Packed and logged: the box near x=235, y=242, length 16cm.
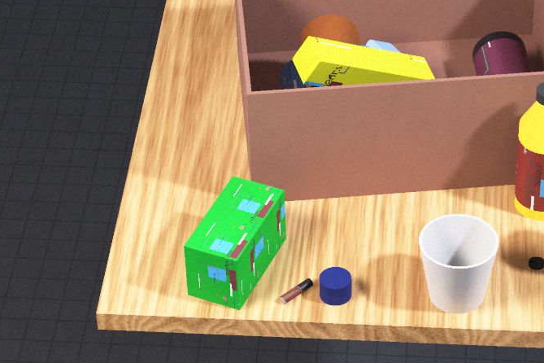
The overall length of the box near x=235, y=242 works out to 16cm.
